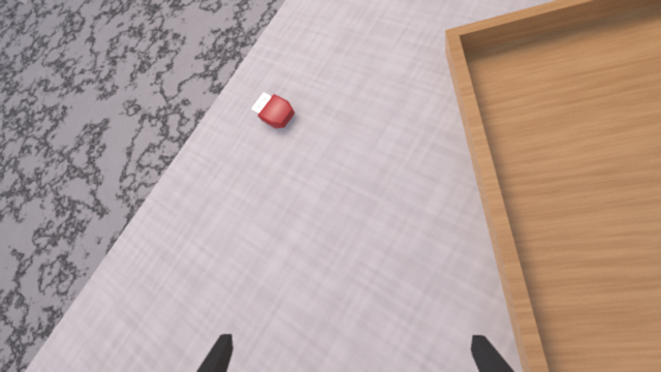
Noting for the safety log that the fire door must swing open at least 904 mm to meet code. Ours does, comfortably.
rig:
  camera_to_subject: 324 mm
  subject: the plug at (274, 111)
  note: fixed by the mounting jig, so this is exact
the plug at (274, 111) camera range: 324 mm.
